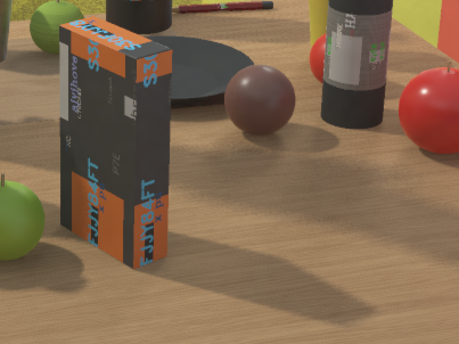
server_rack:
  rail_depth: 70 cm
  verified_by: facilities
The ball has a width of 7 cm.
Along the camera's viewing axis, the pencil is 167 cm out.
